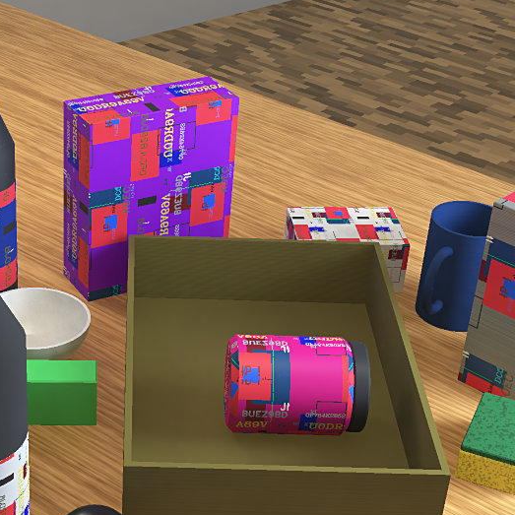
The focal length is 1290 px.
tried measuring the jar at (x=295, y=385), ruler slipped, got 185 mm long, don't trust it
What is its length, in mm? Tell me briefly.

Around 128 mm long.

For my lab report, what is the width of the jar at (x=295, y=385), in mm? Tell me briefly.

87 mm wide.

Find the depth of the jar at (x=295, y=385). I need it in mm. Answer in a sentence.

The jar at (x=295, y=385) sits about 1127 mm away.

